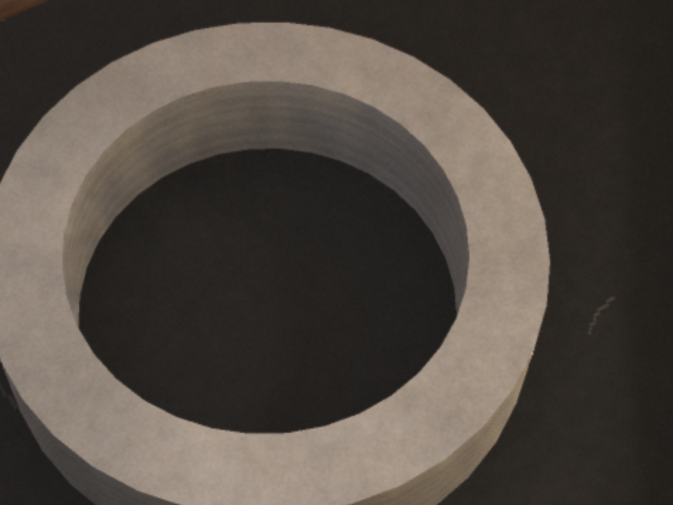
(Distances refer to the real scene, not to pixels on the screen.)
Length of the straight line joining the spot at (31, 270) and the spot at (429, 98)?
0.085 m
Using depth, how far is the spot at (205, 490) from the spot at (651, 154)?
0.127 m
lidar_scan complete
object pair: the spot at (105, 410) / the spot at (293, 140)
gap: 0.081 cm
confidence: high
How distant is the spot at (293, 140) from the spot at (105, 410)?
About 0.081 m, going by the photo. Is 0.081 cm a typo?
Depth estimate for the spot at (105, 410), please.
0.256 m
